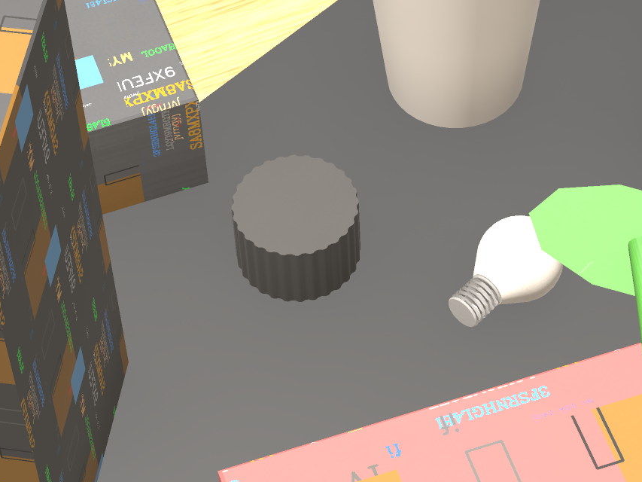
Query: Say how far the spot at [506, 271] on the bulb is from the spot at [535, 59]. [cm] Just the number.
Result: 10.9
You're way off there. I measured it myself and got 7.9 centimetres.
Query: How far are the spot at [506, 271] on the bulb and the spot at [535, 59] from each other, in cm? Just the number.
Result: 7.9
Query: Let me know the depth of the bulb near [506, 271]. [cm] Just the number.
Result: 54.5
